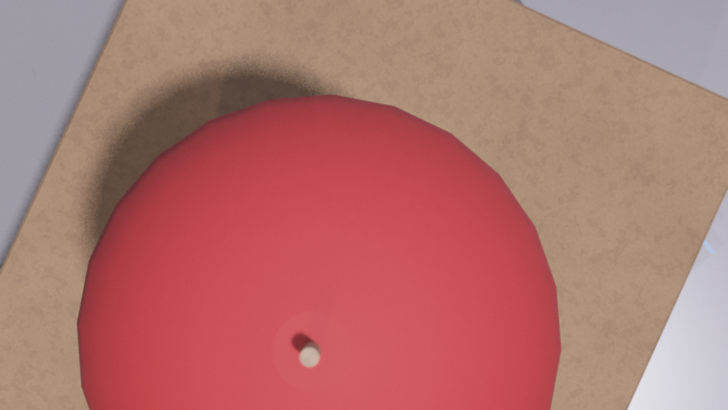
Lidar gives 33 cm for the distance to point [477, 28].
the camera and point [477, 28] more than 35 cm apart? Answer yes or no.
No.
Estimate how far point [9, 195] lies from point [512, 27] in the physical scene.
16 cm
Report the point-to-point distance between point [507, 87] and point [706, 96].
4 cm
